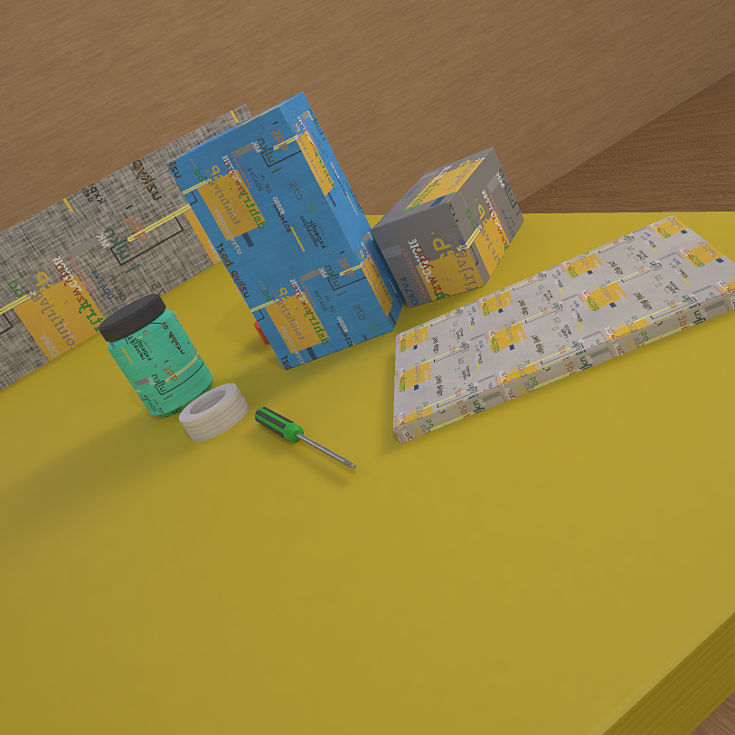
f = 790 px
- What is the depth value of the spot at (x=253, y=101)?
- About 314.2 centimeters.
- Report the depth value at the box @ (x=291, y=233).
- About 59.1 centimeters.
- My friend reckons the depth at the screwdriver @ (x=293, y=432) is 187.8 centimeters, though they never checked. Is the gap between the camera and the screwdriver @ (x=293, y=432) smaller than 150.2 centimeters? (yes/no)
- Yes.
